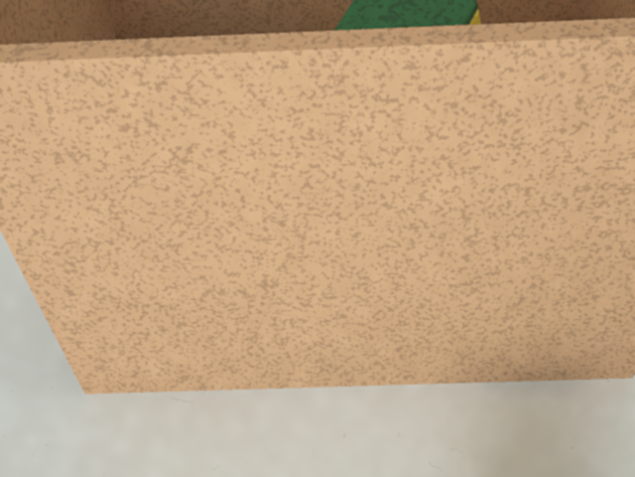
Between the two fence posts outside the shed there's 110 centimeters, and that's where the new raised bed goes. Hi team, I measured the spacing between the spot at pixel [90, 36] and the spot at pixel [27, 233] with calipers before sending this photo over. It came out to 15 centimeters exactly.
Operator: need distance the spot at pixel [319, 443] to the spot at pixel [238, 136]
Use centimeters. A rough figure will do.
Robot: 19
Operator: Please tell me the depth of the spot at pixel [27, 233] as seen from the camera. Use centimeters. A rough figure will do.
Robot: 34
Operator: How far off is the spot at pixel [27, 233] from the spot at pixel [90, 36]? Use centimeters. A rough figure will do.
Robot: 15
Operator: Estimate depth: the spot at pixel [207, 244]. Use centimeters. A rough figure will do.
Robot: 35
